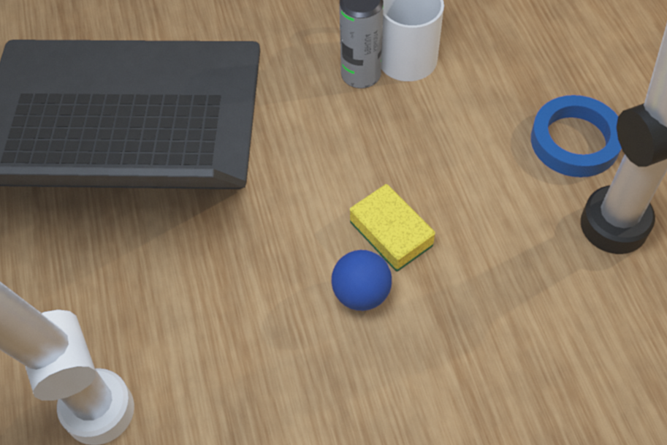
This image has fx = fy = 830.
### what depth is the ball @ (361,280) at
0.879 meters.

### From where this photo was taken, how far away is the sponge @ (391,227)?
0.949 meters.

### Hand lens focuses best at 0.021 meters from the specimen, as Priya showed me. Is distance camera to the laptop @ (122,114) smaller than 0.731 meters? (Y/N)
N.

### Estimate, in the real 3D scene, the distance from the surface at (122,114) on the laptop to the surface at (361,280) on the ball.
0.407 meters.

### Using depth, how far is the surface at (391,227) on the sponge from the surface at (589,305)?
0.236 meters.

